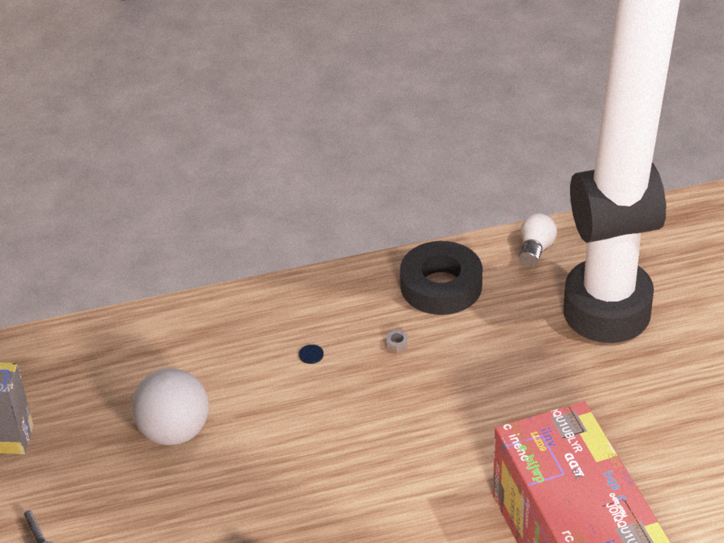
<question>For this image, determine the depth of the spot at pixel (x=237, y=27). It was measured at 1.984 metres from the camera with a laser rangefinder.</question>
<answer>1.984 metres.</answer>
